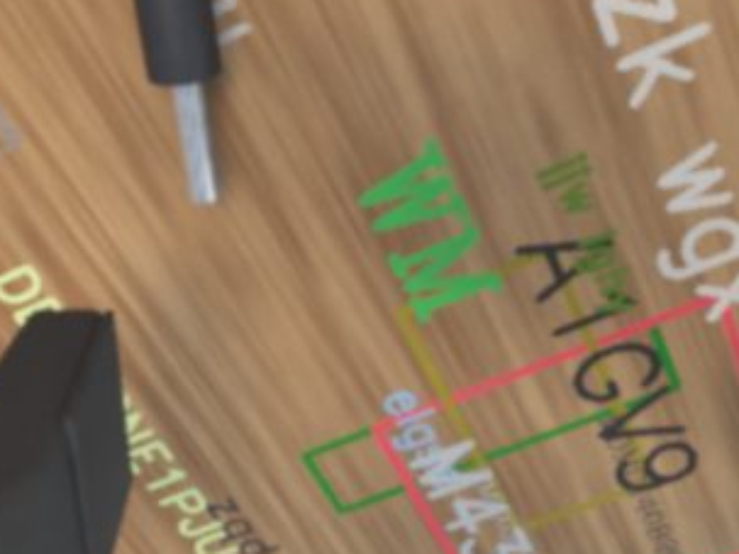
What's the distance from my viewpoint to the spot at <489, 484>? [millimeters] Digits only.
163
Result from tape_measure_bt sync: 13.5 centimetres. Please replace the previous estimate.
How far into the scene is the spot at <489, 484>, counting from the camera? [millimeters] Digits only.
135
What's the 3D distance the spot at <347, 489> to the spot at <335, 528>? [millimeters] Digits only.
8
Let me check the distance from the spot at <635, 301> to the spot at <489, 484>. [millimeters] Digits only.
34
